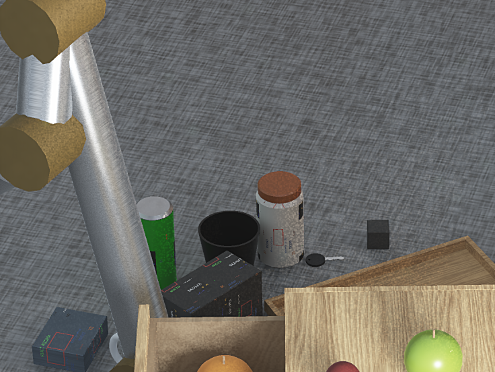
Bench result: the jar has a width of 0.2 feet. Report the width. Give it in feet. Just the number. 0.2
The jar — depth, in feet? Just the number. 10.5
